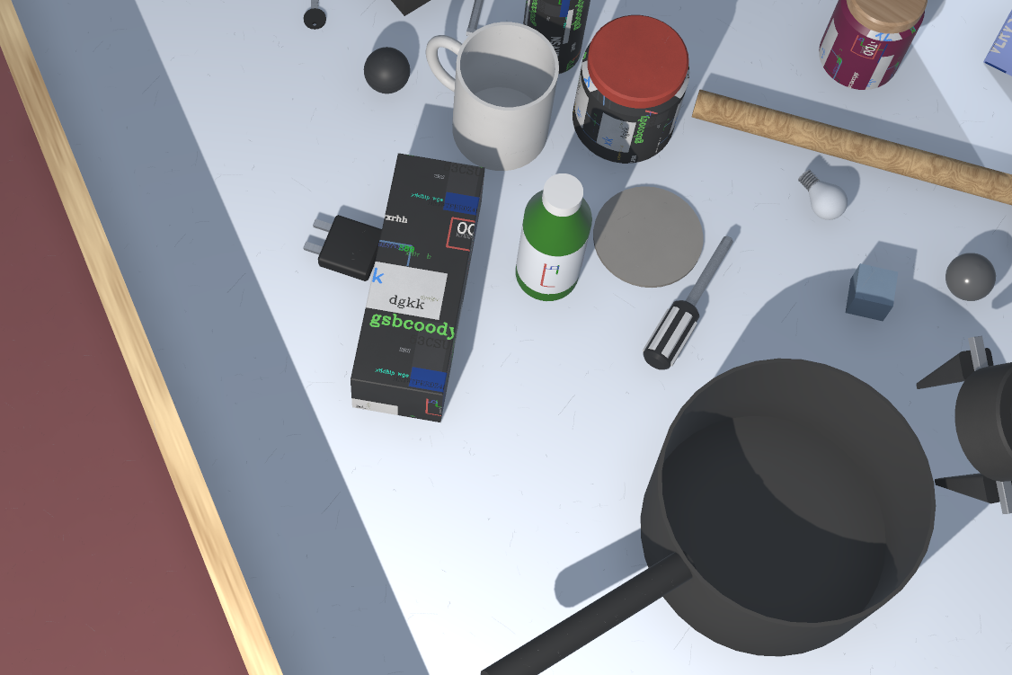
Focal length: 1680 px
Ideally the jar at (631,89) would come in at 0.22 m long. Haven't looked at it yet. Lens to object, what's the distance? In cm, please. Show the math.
Actual size ≈ 12.6 cm
Endpoints: (608, 159), (651, 17)
Apparent size = √((651 - 608)² + (159 - 17)²) = 148 px
Depth = focal length · actual size / apparent size = 1680 · 12.6 / 148 = 143.0 cm
